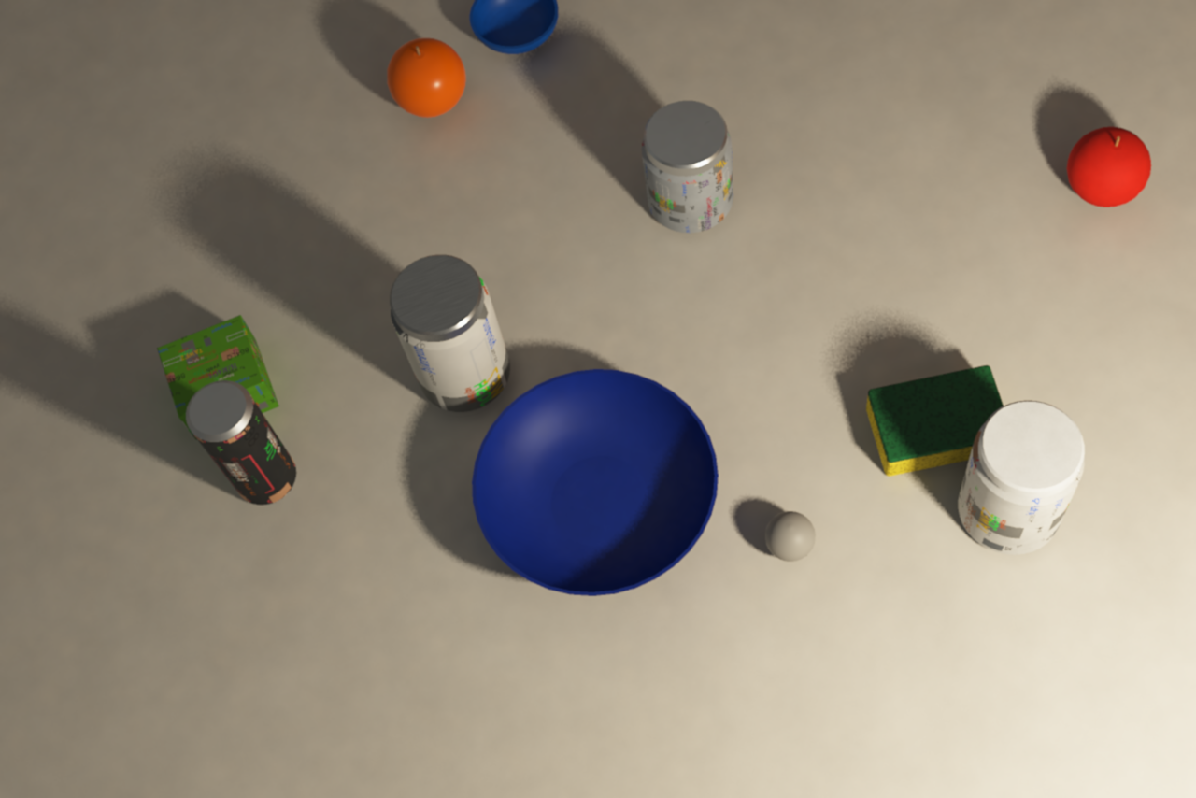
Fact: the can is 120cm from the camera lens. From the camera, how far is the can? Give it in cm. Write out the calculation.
Depth = 120.0 cm (your figure)
So the depth is 120.0 cm.
